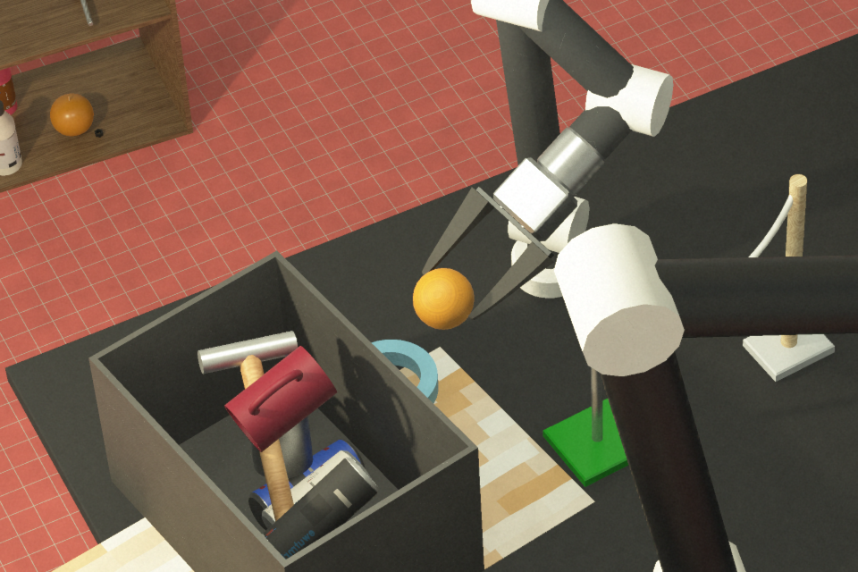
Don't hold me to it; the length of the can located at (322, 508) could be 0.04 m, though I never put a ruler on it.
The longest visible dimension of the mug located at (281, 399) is 0.11 m.
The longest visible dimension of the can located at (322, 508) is 0.13 m.
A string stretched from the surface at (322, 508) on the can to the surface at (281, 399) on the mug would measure 0.13 m.
